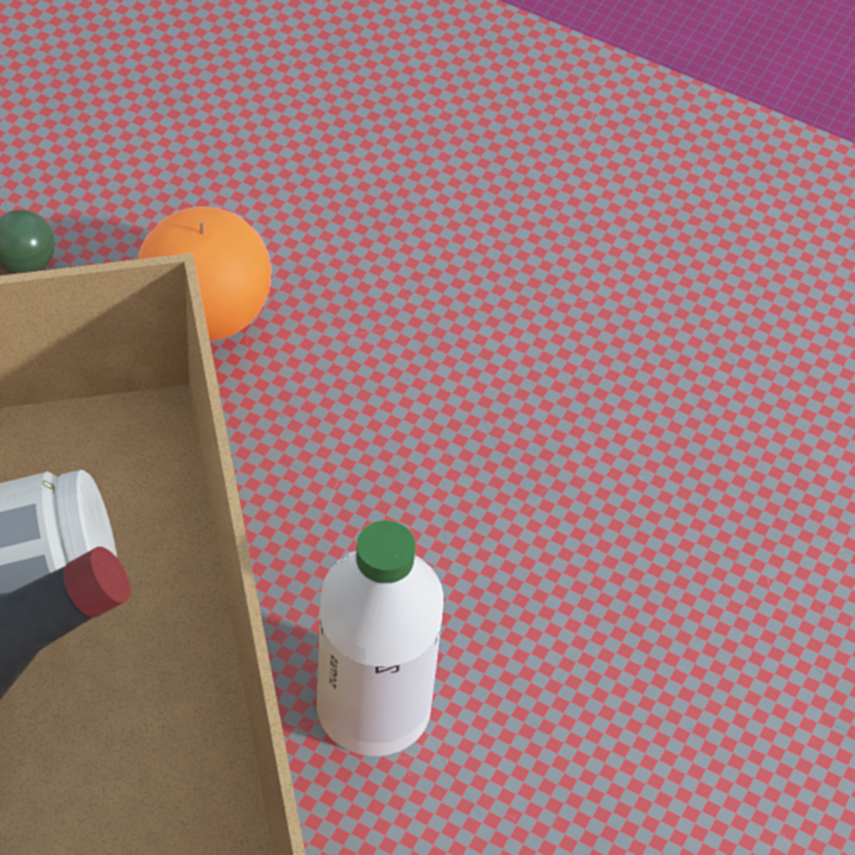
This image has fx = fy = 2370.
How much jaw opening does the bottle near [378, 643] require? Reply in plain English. 0.06 m wide.
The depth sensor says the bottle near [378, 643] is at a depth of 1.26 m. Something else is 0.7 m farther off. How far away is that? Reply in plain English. That would be 1.96 m.
